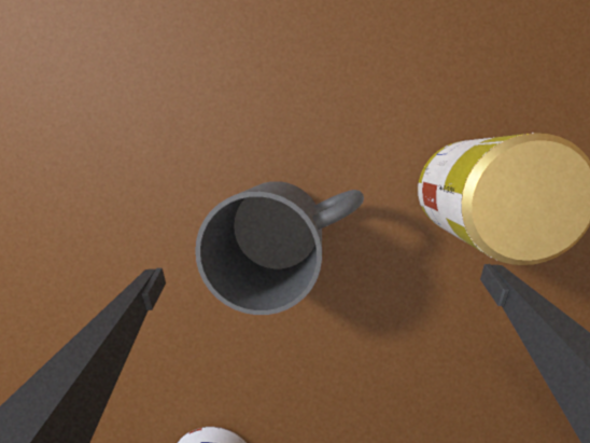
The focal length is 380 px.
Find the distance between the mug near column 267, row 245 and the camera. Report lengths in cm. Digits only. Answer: 33.1
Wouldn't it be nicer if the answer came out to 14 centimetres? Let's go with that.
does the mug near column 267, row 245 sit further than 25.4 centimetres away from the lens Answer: yes
